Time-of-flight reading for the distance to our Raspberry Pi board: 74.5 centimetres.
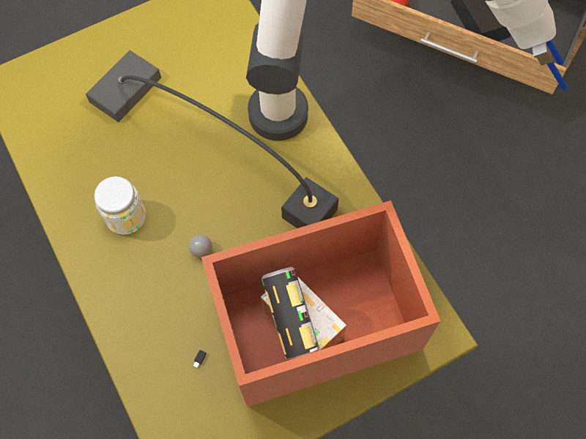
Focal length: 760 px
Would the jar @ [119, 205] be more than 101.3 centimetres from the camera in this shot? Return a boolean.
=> True
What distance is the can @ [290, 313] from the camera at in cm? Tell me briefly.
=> Roughly 111.6 centimetres.
